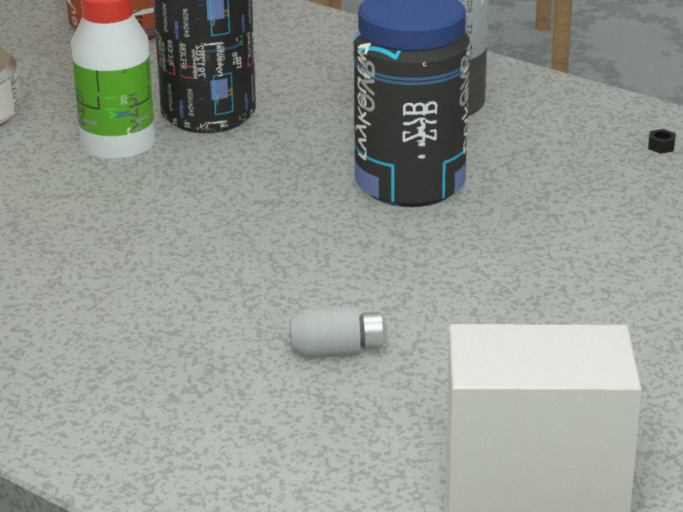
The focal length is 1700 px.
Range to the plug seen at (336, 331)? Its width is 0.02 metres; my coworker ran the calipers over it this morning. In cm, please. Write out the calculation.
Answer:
Actual size ≈ 2.0 cm (given)
Opposite edges: (337, 308), (340, 355)
Size in the image = √((340 − 337)² + (355 − 308)²) = 47 px
Distance = focal length × actual size / size in the image = 1700 × 2.0 / 47 = 72.3 cm
